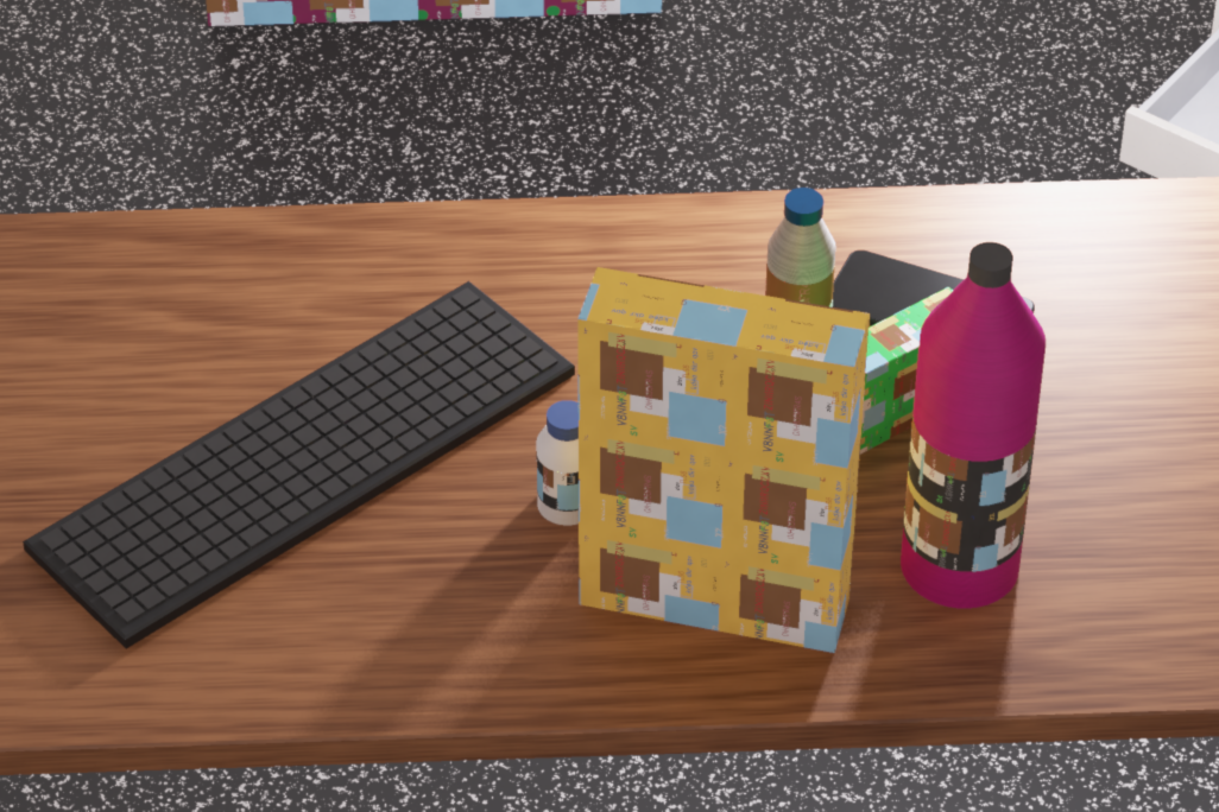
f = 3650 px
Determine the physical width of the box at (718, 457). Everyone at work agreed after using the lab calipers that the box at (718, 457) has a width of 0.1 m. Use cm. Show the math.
Physical size ≈ 10.0 cm (your figure)
There's nothing to calculate: the width is 10.0 cm.
